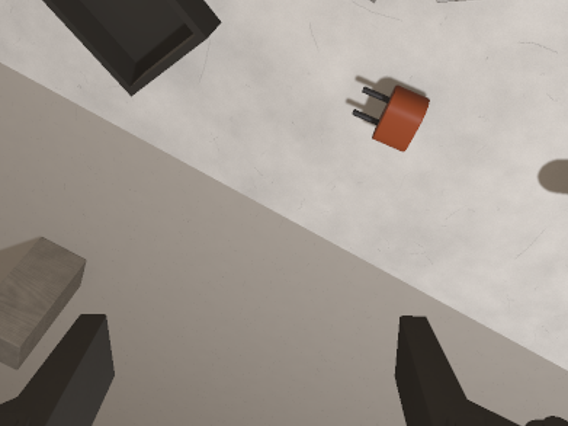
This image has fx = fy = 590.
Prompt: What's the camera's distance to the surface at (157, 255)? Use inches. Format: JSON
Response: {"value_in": 86.2}

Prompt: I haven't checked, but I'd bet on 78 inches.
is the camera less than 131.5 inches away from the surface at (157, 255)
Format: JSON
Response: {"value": true}

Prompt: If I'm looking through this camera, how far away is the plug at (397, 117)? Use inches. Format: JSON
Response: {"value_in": 14.9}

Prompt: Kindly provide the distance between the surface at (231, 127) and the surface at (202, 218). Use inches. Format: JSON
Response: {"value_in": 60.7}

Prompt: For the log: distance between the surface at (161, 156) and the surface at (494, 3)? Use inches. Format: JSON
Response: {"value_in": 62.6}

